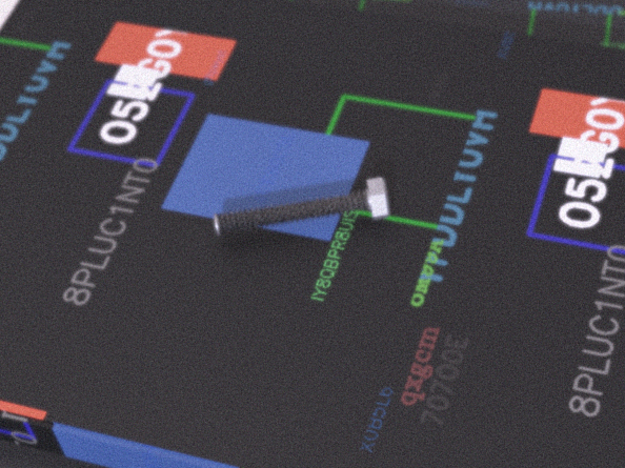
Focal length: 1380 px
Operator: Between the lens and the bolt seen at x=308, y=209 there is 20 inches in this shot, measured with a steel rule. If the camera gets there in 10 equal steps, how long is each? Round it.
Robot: 2 inches.
